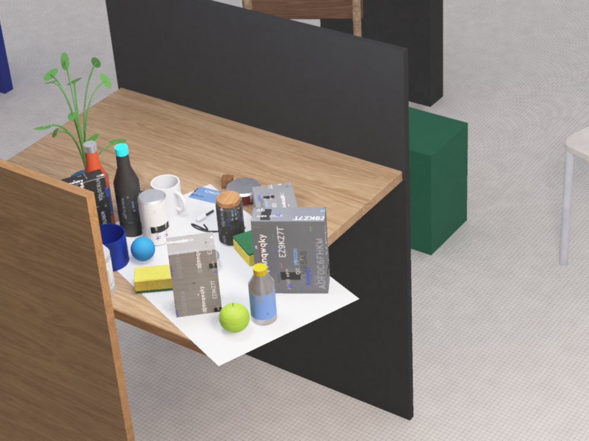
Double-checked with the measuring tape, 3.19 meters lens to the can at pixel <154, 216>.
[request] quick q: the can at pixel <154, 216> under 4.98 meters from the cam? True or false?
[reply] True
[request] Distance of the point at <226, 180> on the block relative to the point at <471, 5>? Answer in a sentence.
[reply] I get 3.02 meters.
